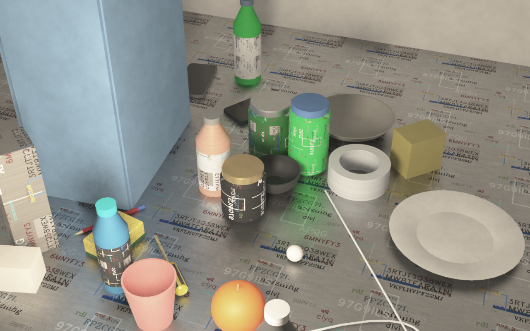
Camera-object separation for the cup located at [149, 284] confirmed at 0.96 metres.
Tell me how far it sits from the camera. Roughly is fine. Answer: 0.96 metres
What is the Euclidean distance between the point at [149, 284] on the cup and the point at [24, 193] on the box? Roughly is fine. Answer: 0.23 metres
